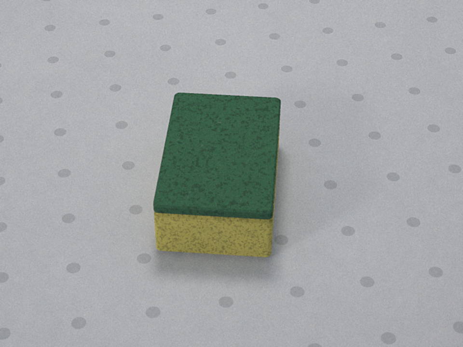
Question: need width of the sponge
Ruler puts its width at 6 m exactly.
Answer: I think there's been a mix-up: it looks like 6 centimeters, not 6 m.

